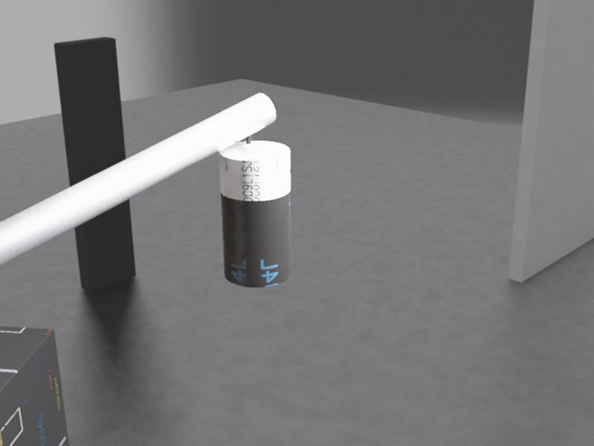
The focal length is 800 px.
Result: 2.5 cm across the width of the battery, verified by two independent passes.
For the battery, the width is 2.5 cm.
